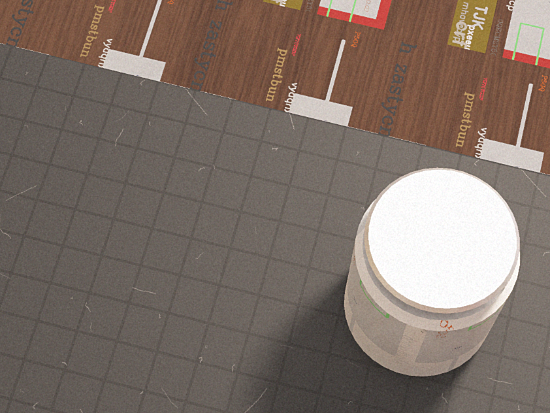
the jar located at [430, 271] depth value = 0.659 metres.
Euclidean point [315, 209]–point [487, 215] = 0.143 metres.
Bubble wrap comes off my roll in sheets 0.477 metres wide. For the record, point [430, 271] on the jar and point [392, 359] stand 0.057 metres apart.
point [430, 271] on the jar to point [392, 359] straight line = 0.057 metres.
